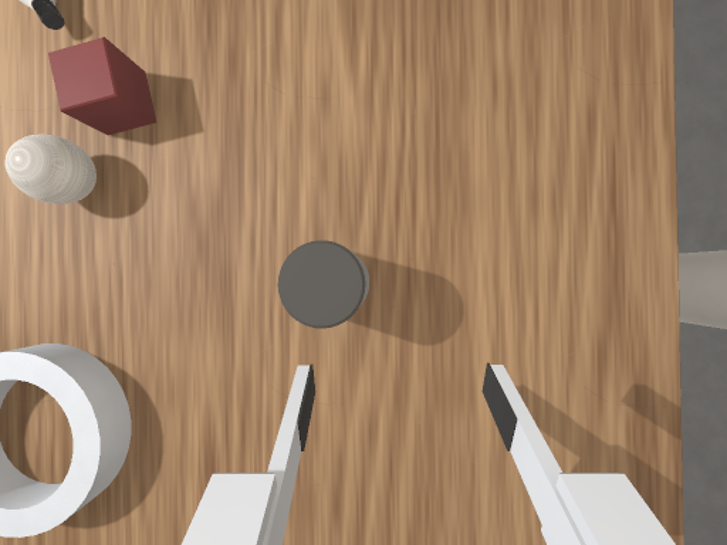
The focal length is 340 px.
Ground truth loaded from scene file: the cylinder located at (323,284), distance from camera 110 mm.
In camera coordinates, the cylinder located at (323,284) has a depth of 110 mm.
